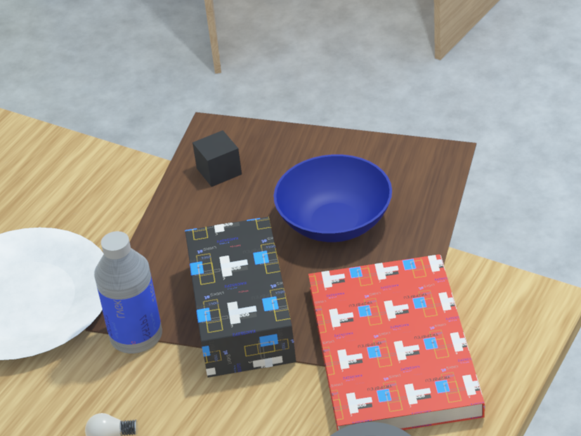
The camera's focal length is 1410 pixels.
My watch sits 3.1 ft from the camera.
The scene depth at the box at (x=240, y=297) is 5.1 ft.
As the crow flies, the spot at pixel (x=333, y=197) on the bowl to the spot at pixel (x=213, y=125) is 0.7 ft.
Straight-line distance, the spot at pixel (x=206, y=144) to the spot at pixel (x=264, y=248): 0.8 ft.
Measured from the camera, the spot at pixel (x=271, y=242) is 5.3 ft away.
